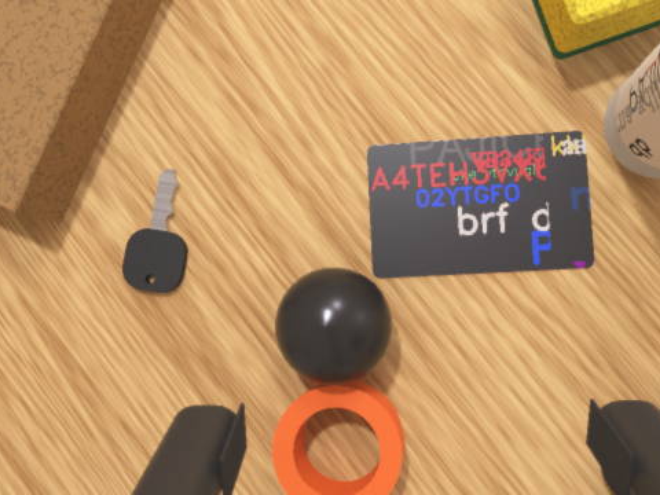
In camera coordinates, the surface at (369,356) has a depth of 206 mm.
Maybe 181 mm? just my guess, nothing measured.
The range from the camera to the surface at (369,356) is 206 mm.
